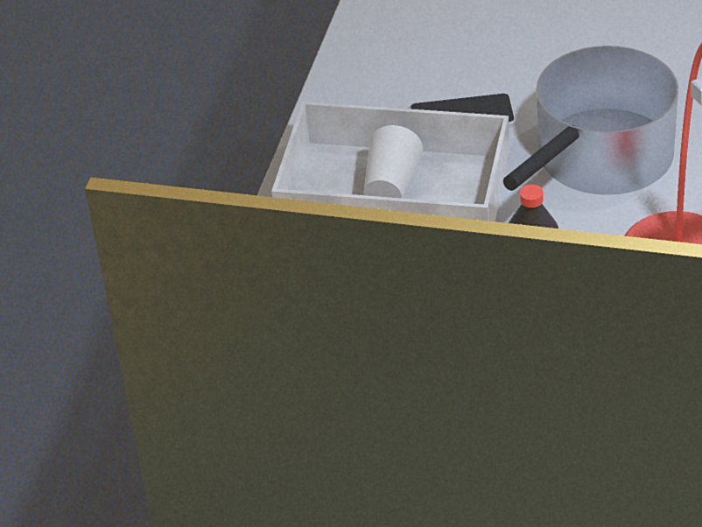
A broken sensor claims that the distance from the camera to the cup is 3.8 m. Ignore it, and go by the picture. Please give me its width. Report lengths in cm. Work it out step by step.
Depth ≈ 305.1 cm
Edge pixels: (367, 158), (417, 165)
Span in pixels = √((417 − 367)² + (165 − 158)²) = 50 px
Focal length ≈ 2180 px
Real span = depth × span in pixels / focal length = 305.1 × 50 / 2180 = 7.0 cm
